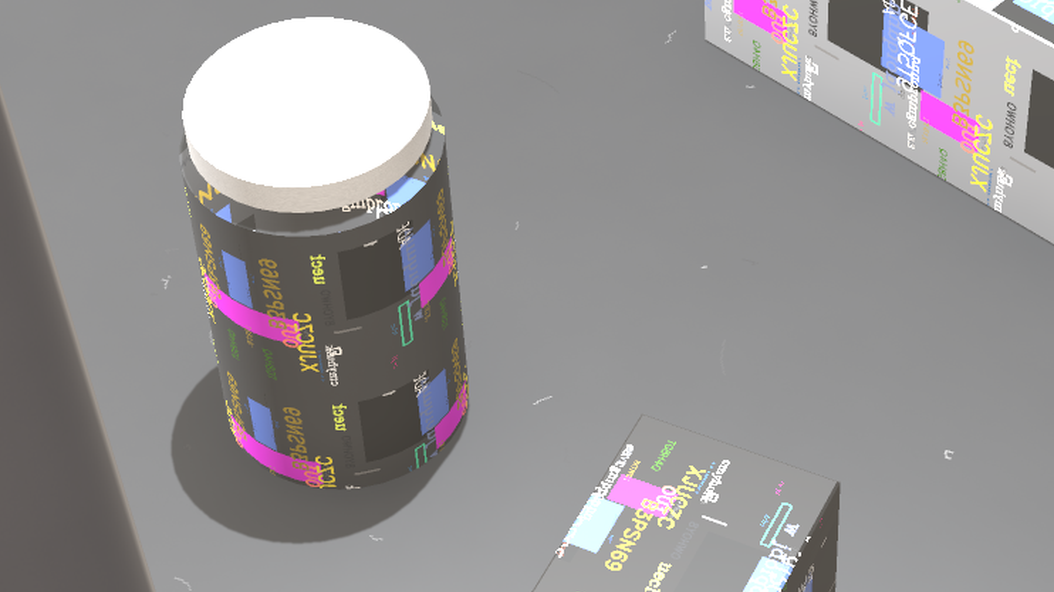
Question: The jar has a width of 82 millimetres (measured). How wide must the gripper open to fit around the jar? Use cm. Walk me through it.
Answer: Actual size ≈ 8.2 cm (from the question)
So the width is 8.2 cm.
